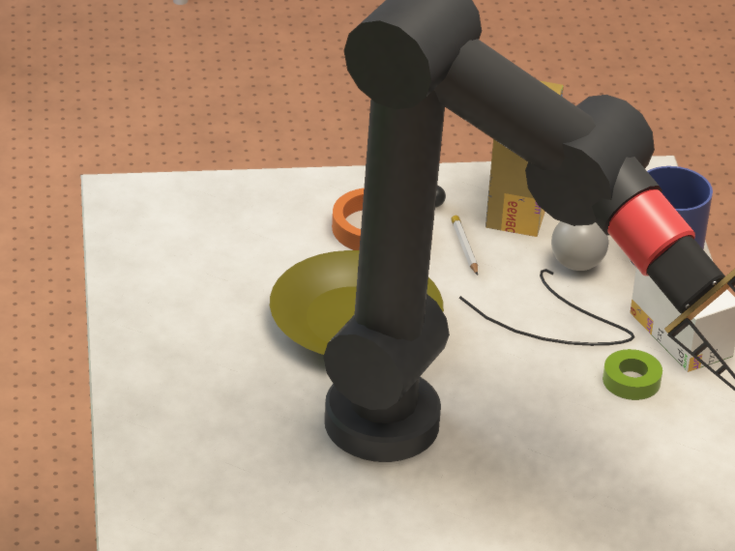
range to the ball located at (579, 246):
2.9 meters
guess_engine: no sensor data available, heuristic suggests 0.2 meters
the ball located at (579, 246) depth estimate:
2.9 meters
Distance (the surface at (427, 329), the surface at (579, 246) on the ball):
0.3 meters
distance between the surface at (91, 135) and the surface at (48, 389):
0.7 meters
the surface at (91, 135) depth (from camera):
4.3 meters
